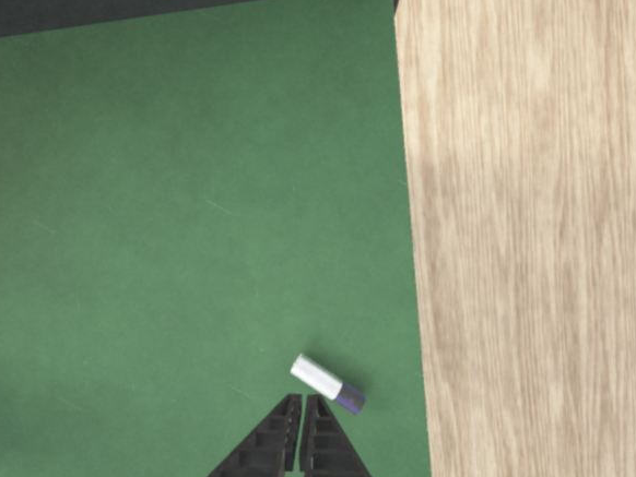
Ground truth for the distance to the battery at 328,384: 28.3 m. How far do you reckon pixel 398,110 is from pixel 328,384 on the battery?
23.2 cm.
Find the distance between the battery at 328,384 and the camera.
28.3 m can't be right. It looks like about 28.3 cm.
